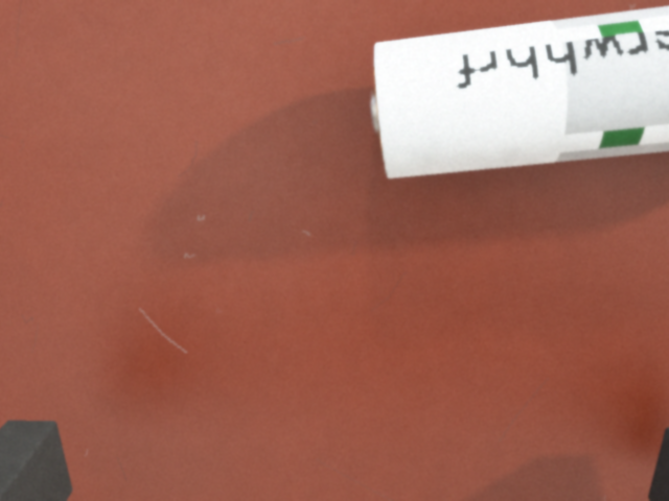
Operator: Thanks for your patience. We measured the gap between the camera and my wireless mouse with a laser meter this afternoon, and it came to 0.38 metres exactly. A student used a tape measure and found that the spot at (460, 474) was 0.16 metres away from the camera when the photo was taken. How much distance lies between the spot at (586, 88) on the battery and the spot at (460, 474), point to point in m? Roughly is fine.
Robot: 0.11 metres
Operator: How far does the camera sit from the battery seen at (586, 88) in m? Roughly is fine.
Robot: 0.11 metres
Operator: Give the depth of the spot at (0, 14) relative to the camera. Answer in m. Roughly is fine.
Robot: 0.15 metres
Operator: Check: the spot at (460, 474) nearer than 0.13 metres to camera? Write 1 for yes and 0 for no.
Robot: 0
